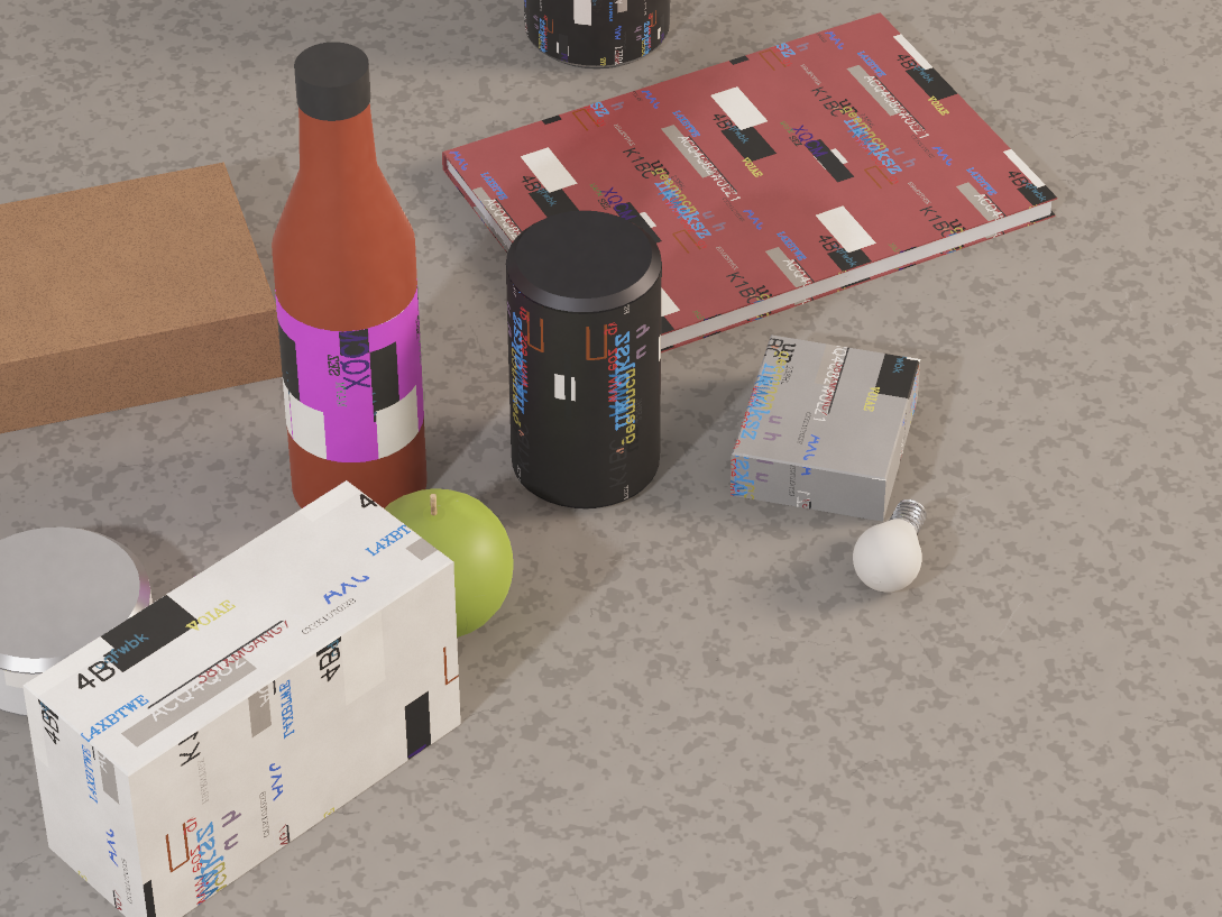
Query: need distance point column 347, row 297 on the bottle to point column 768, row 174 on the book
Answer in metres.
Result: My estimate is 0.32 m.
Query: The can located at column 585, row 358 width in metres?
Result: Around 0.06 m across.
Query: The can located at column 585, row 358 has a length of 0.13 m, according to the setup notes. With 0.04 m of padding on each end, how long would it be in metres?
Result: That would be 0.21 m.
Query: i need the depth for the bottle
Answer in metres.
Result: That's 1.49 m.
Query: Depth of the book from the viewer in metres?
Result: 1.73 m from the camera.
